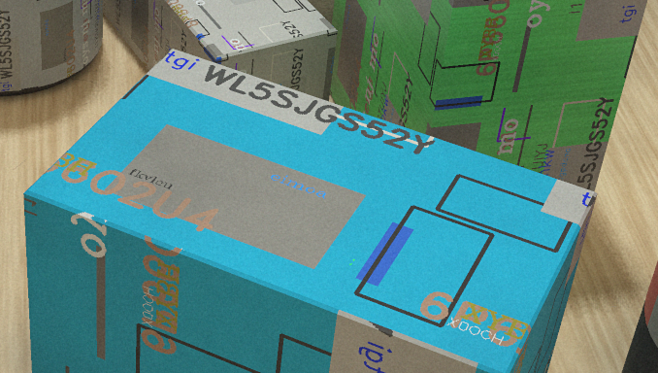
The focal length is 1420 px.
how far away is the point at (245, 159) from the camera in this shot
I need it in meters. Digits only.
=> 0.368
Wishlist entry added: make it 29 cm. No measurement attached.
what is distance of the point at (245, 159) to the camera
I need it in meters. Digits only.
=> 0.368
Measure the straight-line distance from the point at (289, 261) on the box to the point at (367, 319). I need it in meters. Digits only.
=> 0.025
